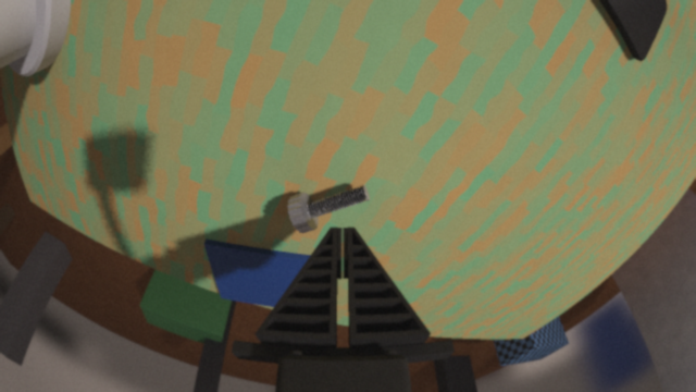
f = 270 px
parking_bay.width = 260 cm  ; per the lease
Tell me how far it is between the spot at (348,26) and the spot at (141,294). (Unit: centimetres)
249.6 cm

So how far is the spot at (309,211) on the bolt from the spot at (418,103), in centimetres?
8.7 cm

